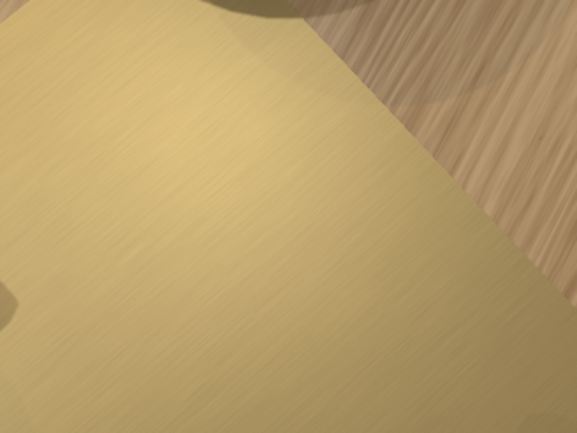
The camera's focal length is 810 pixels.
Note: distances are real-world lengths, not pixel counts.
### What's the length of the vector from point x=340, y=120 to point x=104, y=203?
The distance is about 7 cm.

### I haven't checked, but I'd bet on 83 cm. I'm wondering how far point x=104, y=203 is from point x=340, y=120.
roughly 7 cm

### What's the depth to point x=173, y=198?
It's about 23 cm away.

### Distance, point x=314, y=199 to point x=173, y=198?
Somewhere around 4 cm.

